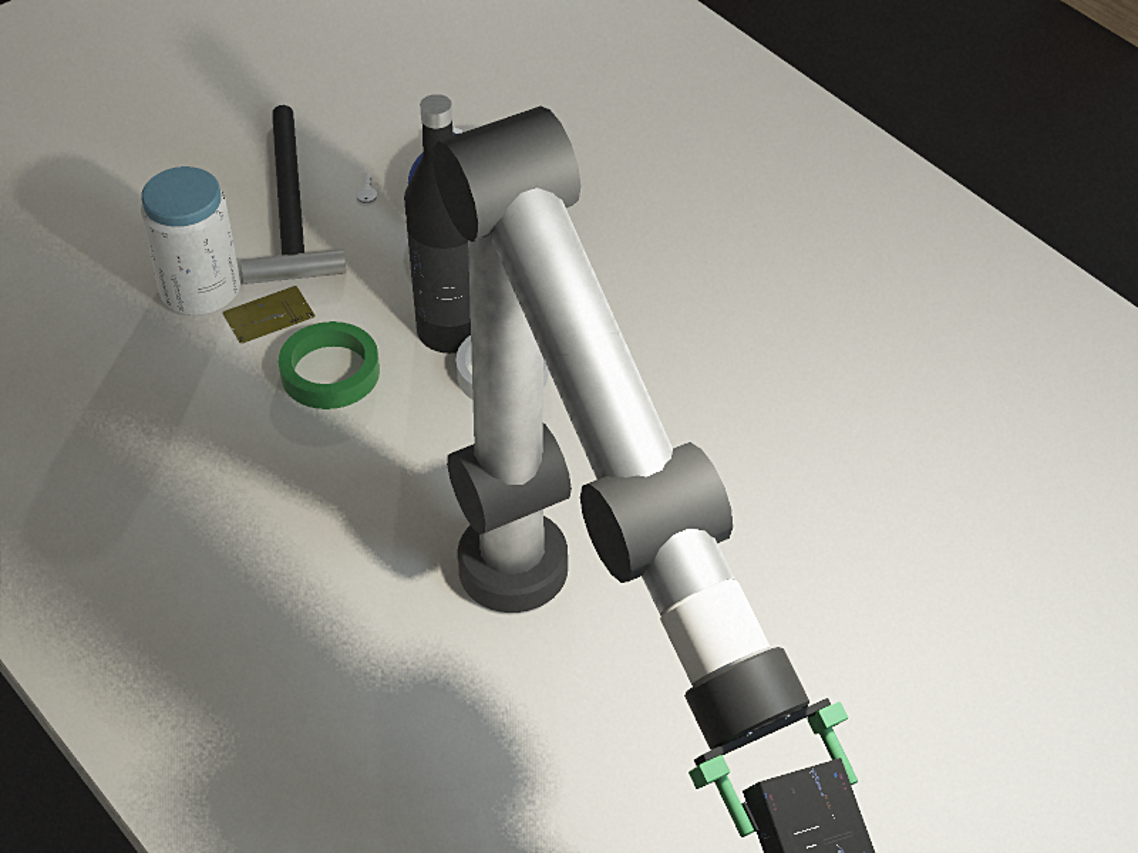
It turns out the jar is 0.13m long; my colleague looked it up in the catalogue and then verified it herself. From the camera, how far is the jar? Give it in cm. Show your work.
Physical span = 13.0 cm (your figure)
Opposite edges: (175, 169), (204, 313)
Apparent span = √((204 - 175)² + (313 - 169)²) = 147 px
Focal length ≈ 2030 px
Depth = focal length × physical span / apparent span = 2030 × 13.0 / 147 = 179.5 cm
